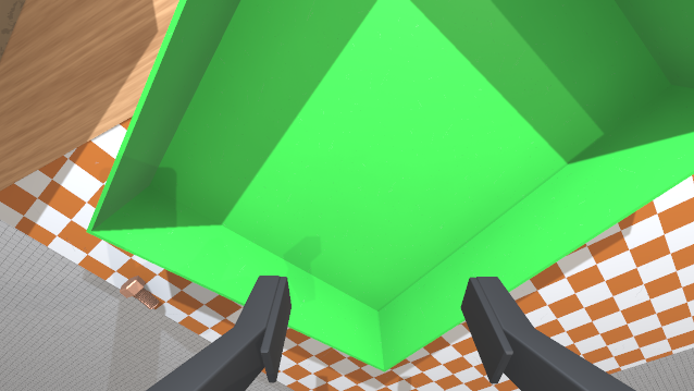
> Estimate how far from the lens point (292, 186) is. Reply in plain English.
Approximately 20.9 centimetres.
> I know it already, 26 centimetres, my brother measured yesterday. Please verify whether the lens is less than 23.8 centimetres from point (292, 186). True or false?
false
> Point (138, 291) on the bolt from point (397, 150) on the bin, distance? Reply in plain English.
31.6 centimetres
